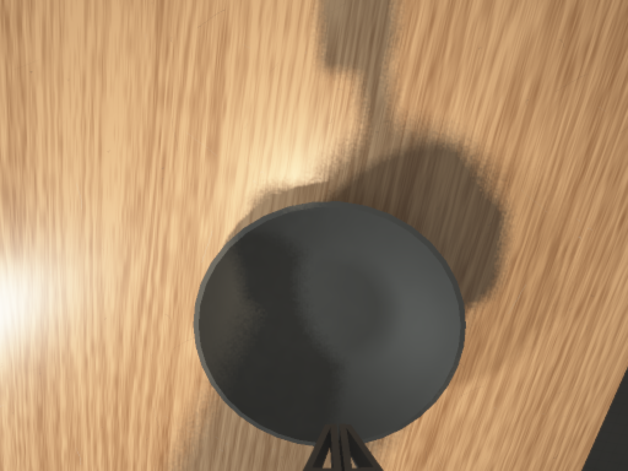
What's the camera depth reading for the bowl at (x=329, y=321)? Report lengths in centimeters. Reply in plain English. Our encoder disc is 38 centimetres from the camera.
Maybe 23.4 cm.
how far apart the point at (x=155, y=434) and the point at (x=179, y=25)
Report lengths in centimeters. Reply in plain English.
About 27.8 cm apart.
